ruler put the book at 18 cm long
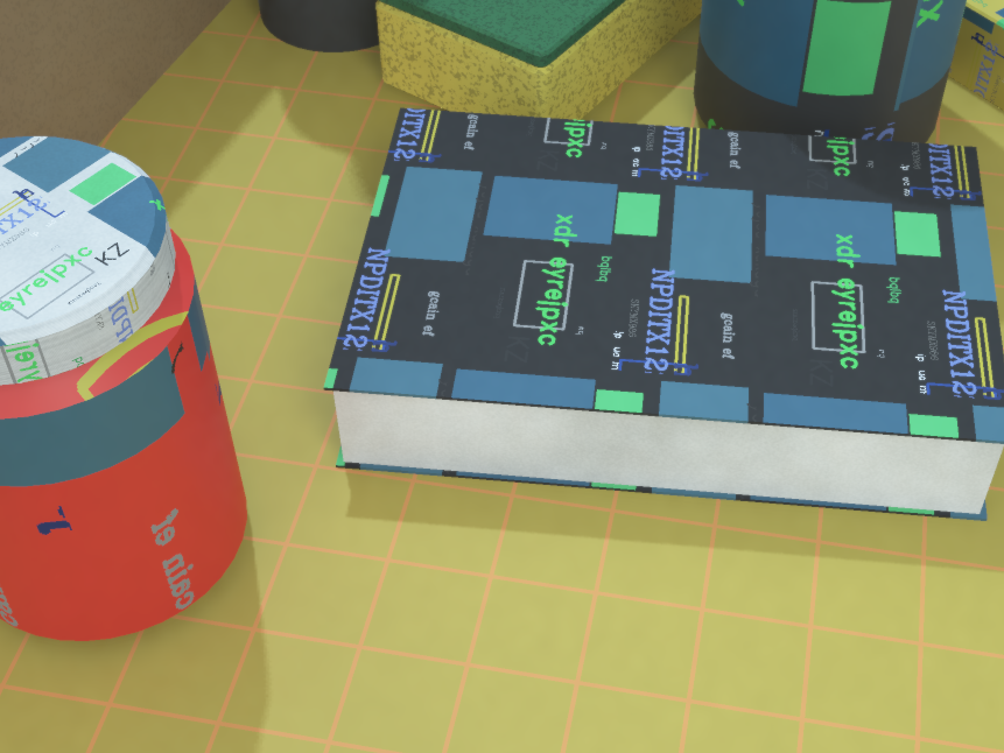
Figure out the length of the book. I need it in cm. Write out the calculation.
Real span = 18.0 cm, as given
Answer: 18.0 cm
